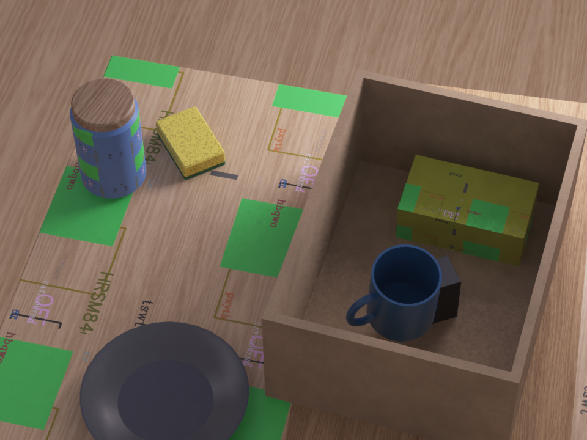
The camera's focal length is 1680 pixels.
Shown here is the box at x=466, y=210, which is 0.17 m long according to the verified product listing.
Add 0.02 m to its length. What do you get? 0.19 m.
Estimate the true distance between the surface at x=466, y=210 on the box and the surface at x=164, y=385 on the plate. 0.45 m.
